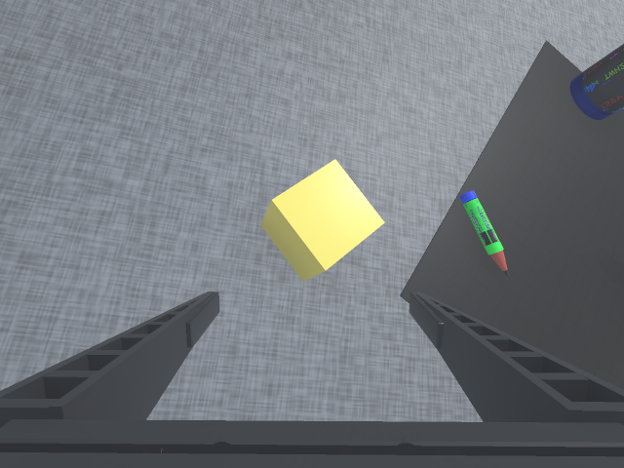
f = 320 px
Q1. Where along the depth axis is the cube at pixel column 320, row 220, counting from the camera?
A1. 21.1 centimetres

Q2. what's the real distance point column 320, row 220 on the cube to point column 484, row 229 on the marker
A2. 18.4 centimetres

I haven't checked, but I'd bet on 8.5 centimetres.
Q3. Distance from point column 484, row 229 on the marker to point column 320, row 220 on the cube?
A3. 18.4 centimetres

